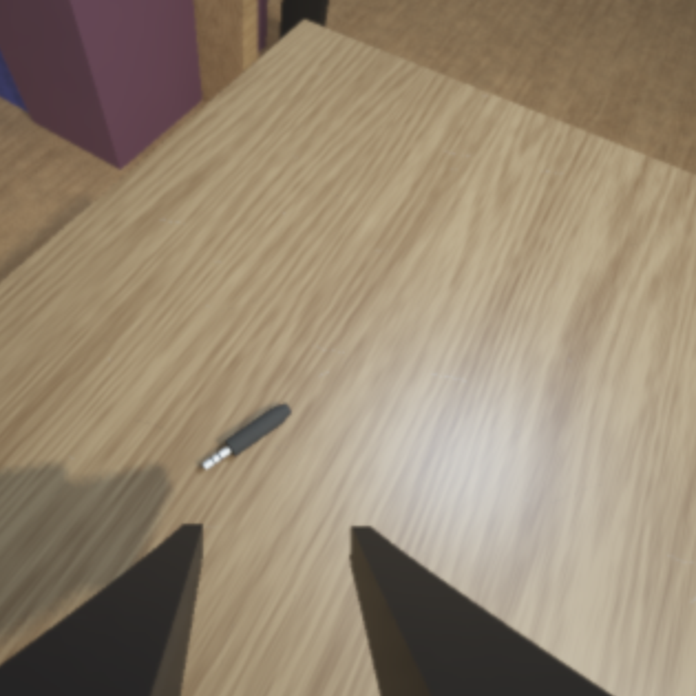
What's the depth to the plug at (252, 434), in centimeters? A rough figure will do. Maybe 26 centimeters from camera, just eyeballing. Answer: Roughly 22 centimeters.
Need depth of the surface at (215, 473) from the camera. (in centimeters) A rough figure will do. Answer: About 22 centimeters.
